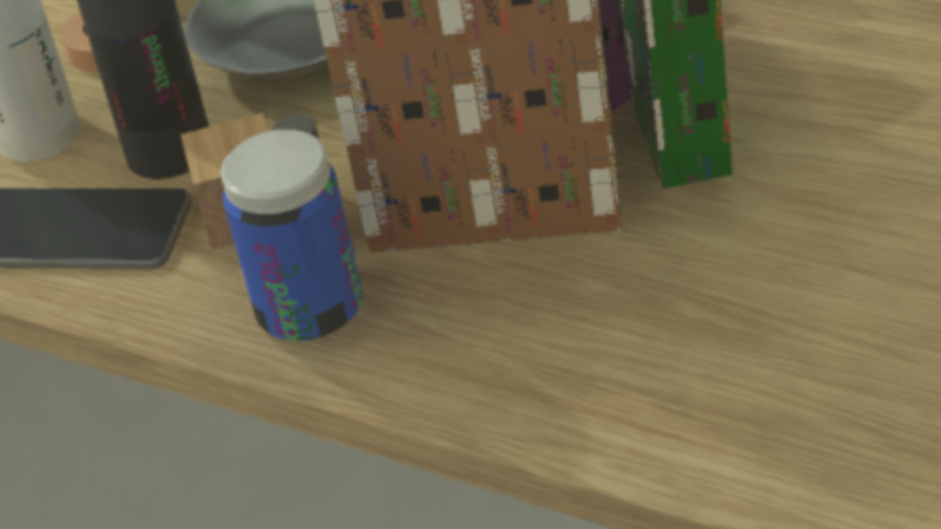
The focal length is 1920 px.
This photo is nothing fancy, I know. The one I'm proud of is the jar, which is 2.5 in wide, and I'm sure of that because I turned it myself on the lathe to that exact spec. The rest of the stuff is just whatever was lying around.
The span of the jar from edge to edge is 2.5 in.
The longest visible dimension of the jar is 4.9 in.
